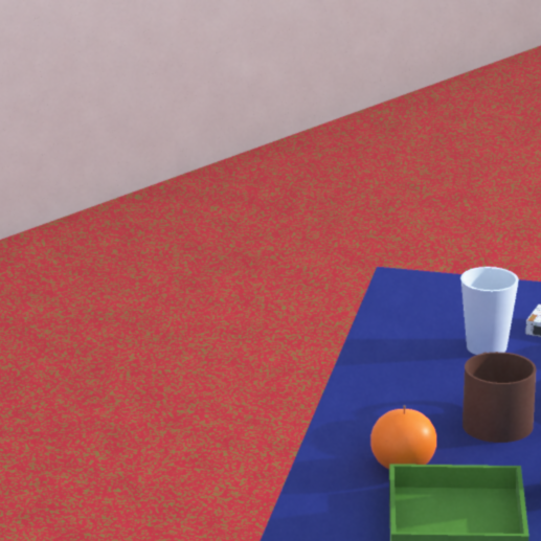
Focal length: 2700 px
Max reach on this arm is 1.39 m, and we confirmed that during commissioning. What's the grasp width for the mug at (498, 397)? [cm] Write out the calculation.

Depth ≈ 321.3 cm
Endpoints: (464, 395), (534, 398)
Apparent size = √((534 − 464)² + (398 − 395)²) = 70 px
Physical size = depth × apparent size / focal length = 321.3 × 70 / 2700 = 8.3 cm
